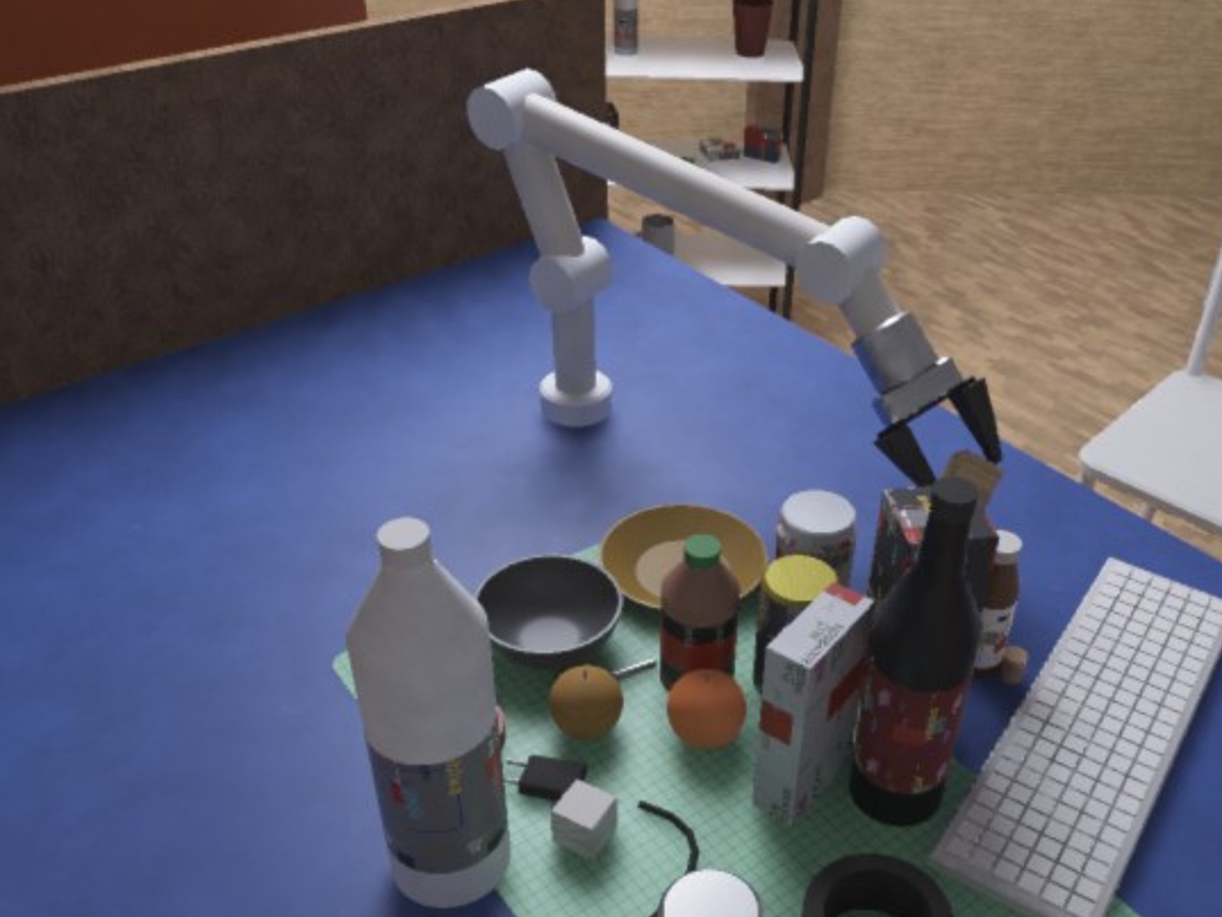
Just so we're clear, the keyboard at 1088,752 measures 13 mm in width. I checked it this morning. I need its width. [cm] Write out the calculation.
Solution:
13 mm can't be right, so I'll go by the picture.
Distance: about 102.9 cm
Edge pixels: (1020, 704), (1167, 778)
Apparent size = sqrt((1167 - 1020)^2 + (778 - 704)^2) = 165 px
Focal length: about 1230 px
True size = distance * apparent size / focal length = 102.9 * 165 / 1230 = 13.8 cm
